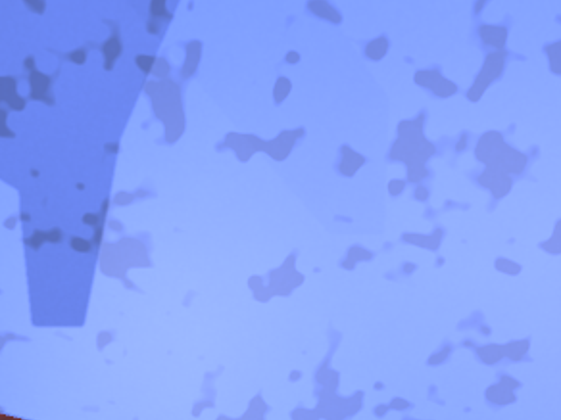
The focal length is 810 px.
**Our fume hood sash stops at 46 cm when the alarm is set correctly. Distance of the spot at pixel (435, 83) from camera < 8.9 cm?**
no

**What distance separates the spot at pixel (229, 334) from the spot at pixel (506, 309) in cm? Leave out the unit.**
4.5

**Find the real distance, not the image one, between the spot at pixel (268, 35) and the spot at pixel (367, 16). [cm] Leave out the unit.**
1.4

